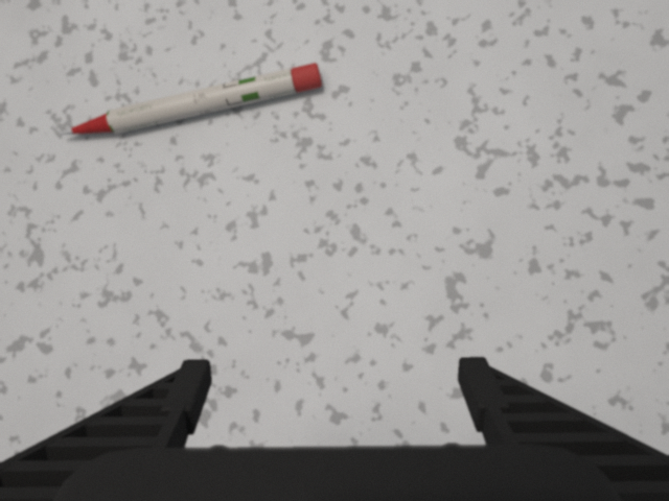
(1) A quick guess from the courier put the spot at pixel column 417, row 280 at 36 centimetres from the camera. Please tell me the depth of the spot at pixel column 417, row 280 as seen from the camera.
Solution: Maybe 27.5 centimetres.
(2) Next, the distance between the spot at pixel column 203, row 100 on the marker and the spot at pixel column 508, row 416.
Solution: They're about 23.8 centimetres apart.
